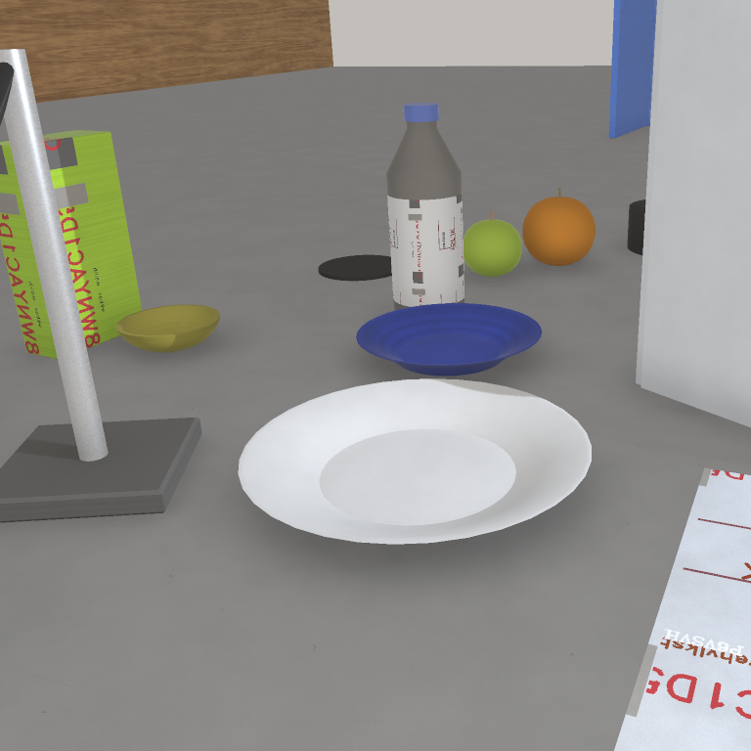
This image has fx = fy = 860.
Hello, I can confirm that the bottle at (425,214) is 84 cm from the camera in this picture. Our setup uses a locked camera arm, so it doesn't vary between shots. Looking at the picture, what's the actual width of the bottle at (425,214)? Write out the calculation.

Depth = 84.0 cm (given)
Endpoints: (388, 207), (462, 203)
Apparent size = √((462 - 388)² + (207 - 203)²) = 74 px
Actual size = depth × apparent size / focal length = 84.0 × 74 / 860 = 7.2 cm
